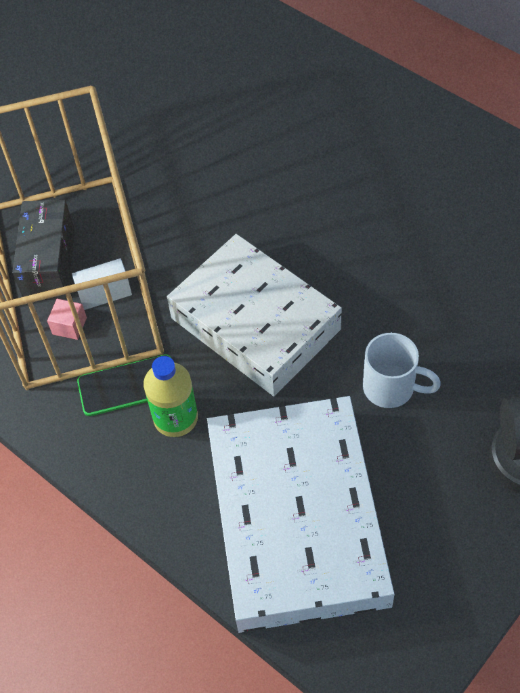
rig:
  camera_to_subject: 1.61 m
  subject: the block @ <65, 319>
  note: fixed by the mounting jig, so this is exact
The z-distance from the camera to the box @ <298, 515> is 1.42 m.
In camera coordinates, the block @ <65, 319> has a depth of 1.61 m.
